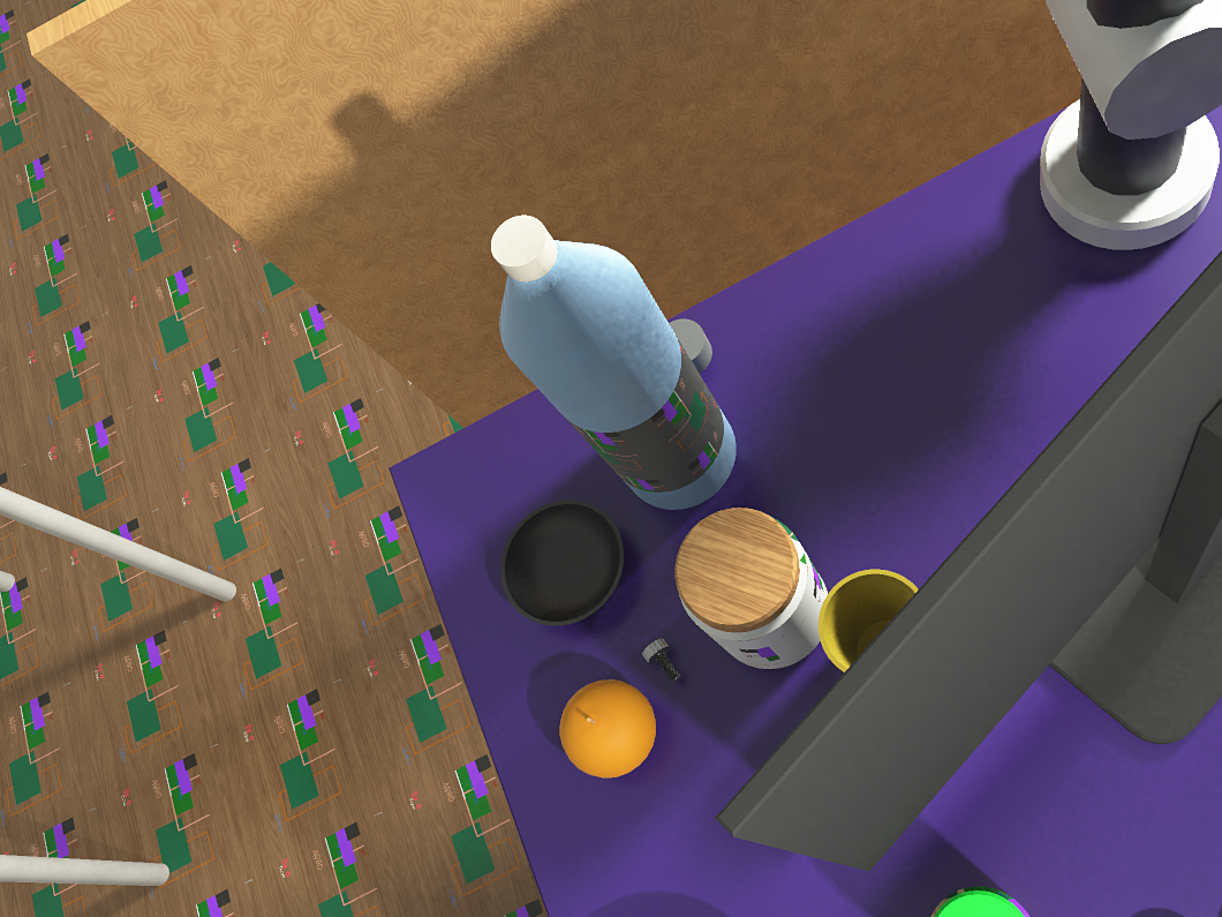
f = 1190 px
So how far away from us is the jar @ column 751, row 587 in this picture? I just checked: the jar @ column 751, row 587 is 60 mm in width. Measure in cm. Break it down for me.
Physical span ≈ 6.0 cm, as given
Edge pixels: (708, 633), (799, 542)
Span in pixels = sqrt((799 - 708)^2 + (633 - 542)^2) = 129 px
Depth = focal length * physical span / span in pixels = 1190 * 6.0 / 129 = 55.3 cm
